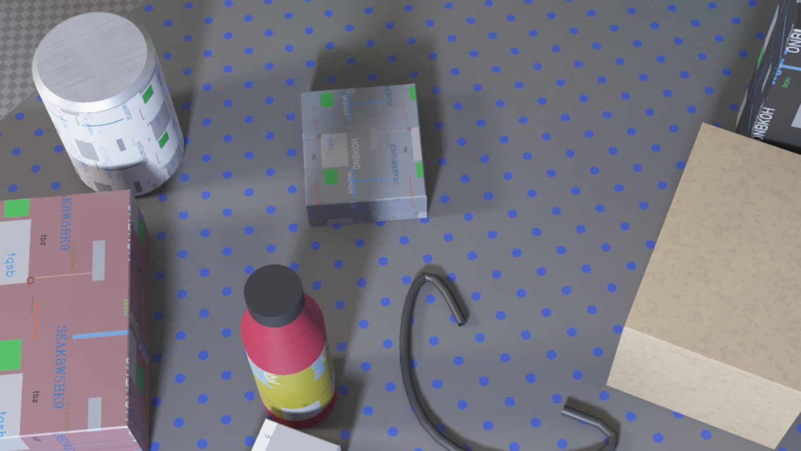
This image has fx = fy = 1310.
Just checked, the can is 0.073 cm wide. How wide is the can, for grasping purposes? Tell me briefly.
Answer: About 0.073 metres, going by the photo. Is 0.073 cm a typo?
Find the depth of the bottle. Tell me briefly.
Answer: Depth: 0.689 metres.
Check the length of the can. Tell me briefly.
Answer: About 0.125 metres.
